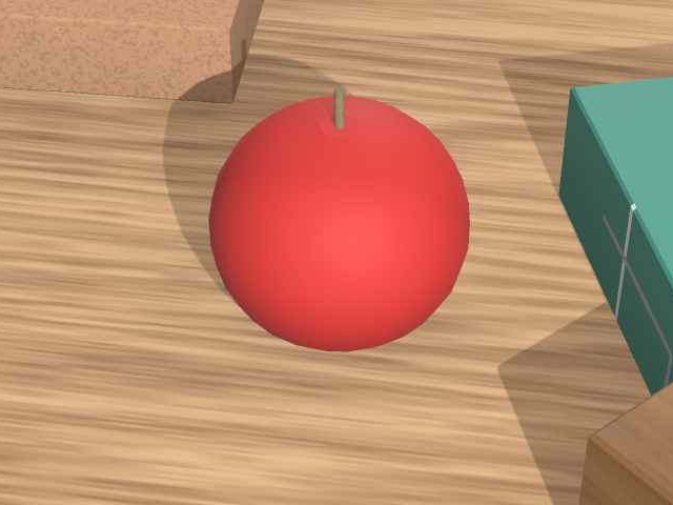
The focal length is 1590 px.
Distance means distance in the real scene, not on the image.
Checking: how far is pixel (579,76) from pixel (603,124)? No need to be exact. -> 3 inches
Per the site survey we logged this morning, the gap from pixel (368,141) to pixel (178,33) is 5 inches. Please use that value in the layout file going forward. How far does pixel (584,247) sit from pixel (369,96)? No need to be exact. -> 4 inches
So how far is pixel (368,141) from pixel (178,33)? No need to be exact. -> 5 inches
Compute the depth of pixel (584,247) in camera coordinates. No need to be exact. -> 18 inches
